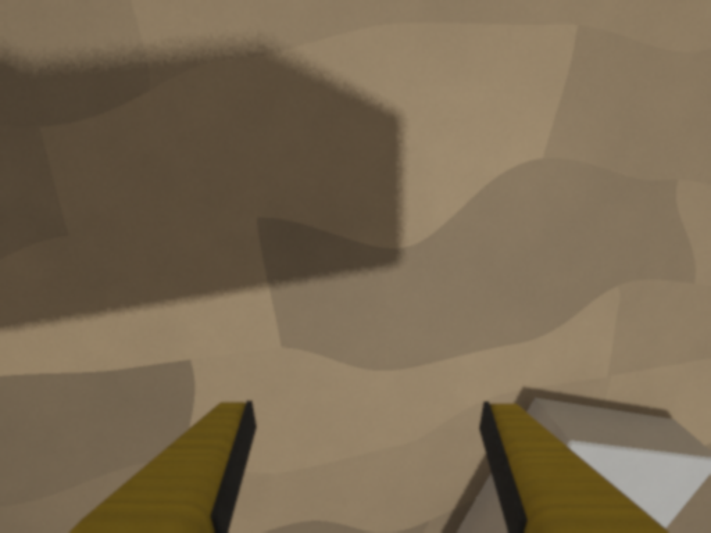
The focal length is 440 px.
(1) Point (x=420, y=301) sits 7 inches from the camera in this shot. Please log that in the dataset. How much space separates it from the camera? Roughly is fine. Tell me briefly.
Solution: From what you told me, 7 inches.
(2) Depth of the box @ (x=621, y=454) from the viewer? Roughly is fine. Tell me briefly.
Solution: 8 inches from the camera.
